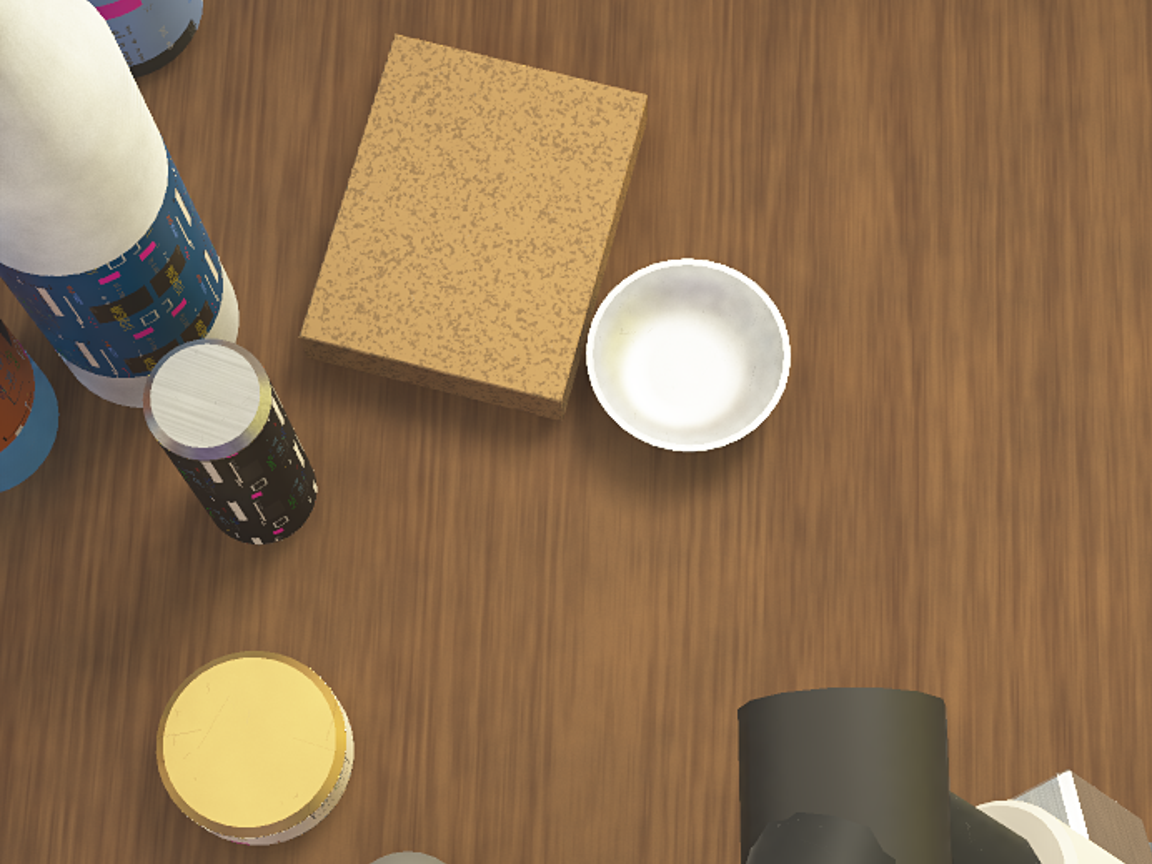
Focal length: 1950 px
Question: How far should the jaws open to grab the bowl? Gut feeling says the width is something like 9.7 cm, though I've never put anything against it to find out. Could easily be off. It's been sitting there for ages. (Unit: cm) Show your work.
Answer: Depth ≈ 92.7 cm
Opposite edges: (618, 285), (758, 425)
Apparent size = √((758 − 618)² + (425 − 285)²) = 198 px
True size = depth × apparent size / focal length = 92.7 × 198 / 1950 = 9.4 cm
